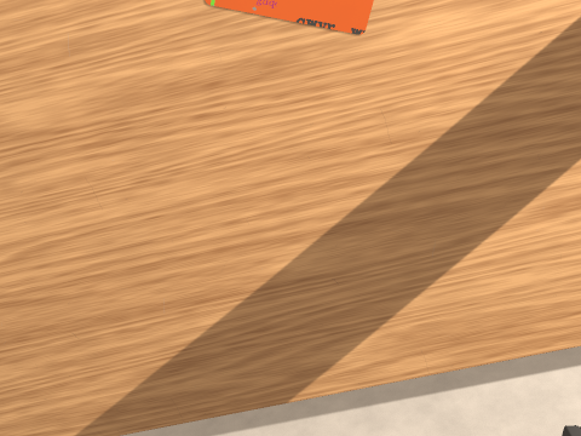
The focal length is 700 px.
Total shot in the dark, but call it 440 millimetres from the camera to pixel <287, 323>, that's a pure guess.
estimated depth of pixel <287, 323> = 461 millimetres.
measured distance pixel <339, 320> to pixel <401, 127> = 136 millimetres.
